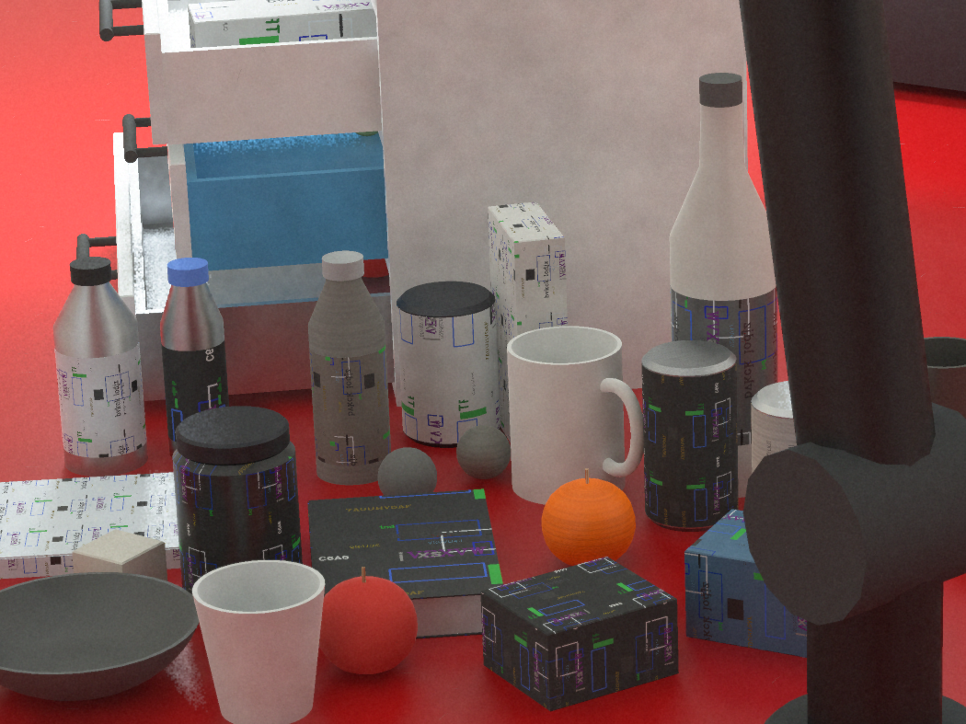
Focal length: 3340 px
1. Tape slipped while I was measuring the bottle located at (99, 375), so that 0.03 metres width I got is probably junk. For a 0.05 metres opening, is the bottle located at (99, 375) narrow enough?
no
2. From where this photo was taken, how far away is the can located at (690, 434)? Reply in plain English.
Roughly 2.31 metres from the viewpoint.
